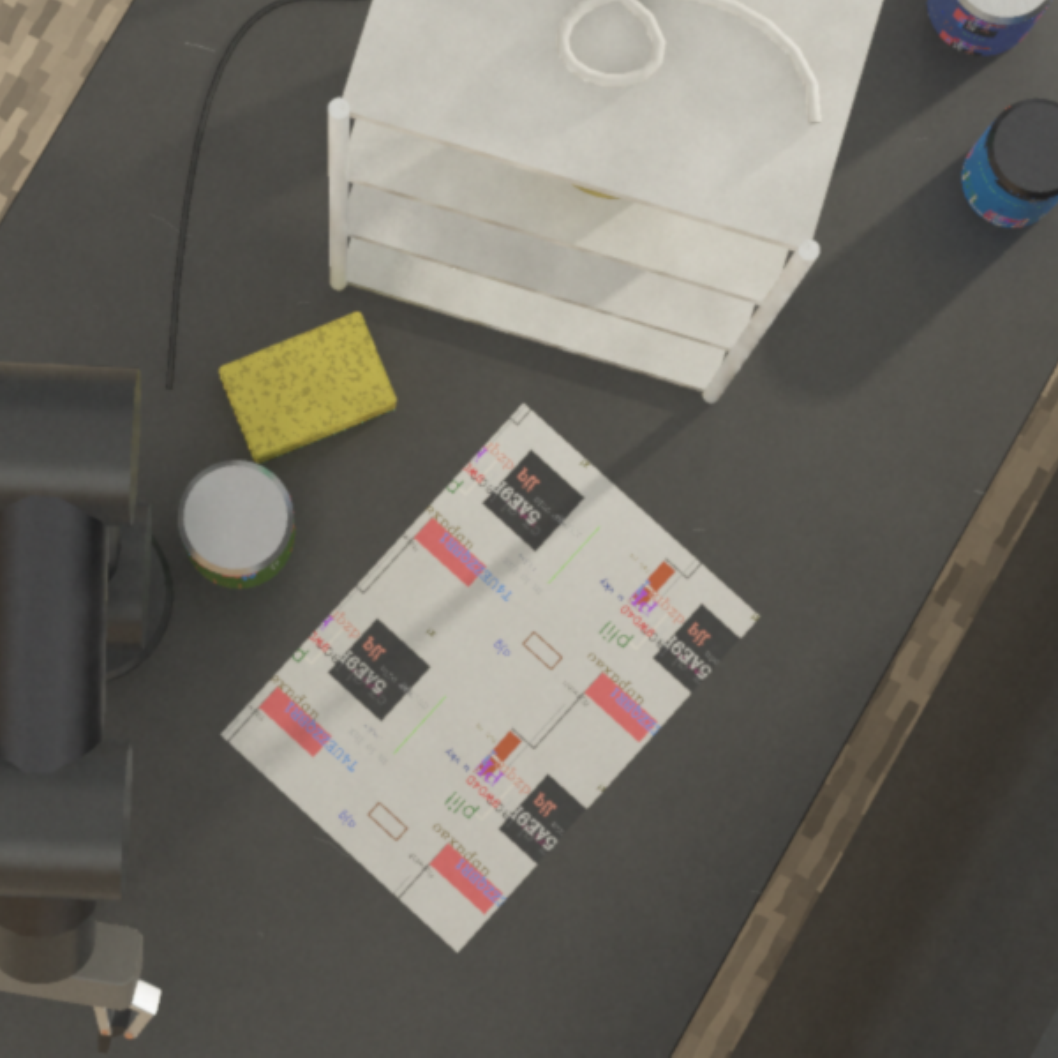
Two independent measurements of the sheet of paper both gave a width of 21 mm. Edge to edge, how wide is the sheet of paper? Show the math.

21 mm can't be right, so I'll go by the picture.
Depth ≈ 291.3 cm
Edges: (372, 570), (607, 783)
Size in the image = √((607 - 372)² + (783 - 570)²) = 317 px
Focal length ≈ 4420 px
Physical size = depth · size in the image / focal length = 291.3 · 317 / 4420 = 20.9 cm
